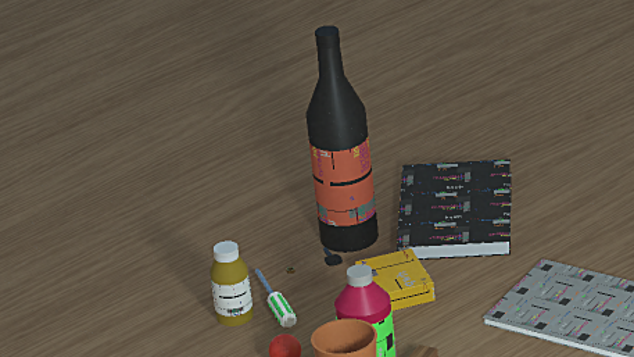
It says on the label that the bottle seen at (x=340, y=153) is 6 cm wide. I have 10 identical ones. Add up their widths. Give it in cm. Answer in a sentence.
It works out to 60 cm.
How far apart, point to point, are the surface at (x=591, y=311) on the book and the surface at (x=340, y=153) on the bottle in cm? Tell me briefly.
31 cm
